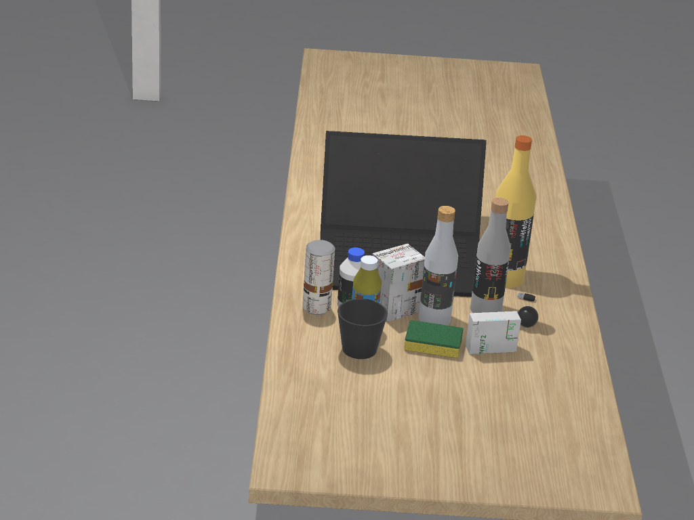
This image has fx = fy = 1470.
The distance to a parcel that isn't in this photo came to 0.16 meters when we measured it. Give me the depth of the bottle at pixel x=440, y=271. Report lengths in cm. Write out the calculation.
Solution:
Real size: about 5.8 cm
Opposite edges: (424, 263), (457, 266)
Apparent size = sqrt((457 - 424)^2 + (266 - 263)^2) = 33 px
Distance from the camera = focal length * real size / apparent size = 1470 * 5.8 / 33 = 258.4 cm
